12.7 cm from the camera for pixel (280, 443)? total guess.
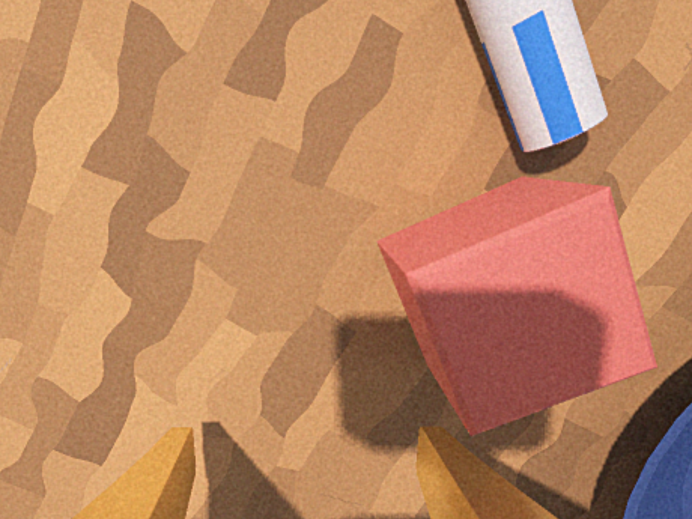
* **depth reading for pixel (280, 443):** 14.6 cm
